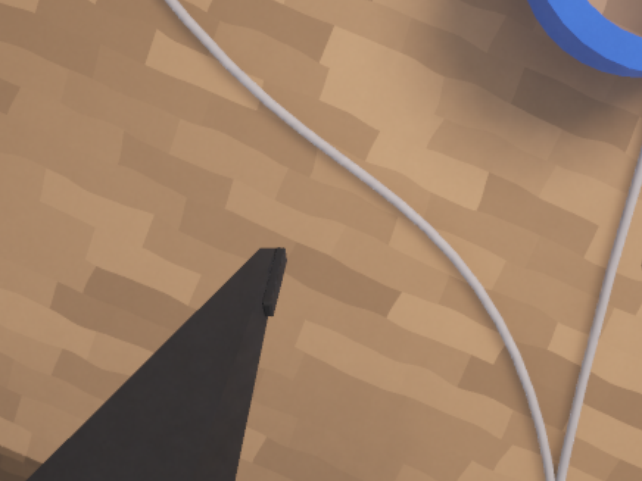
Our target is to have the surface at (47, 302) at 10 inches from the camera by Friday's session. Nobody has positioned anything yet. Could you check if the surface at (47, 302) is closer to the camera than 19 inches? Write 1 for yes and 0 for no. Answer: 1
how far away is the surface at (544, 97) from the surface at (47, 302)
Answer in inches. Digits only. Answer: 9
